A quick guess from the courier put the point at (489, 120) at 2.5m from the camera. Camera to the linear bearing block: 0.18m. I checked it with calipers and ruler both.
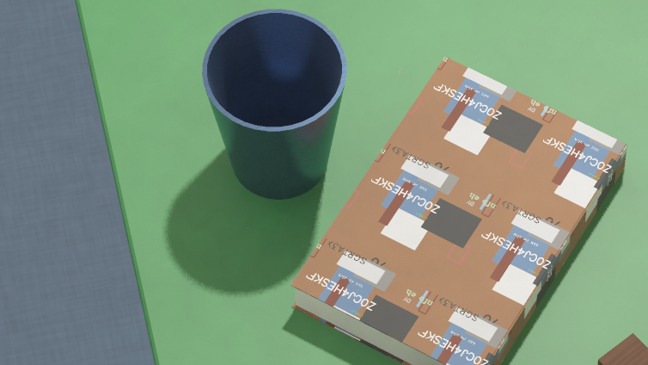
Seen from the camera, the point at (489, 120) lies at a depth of 2.05m.
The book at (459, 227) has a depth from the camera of 2.01m.
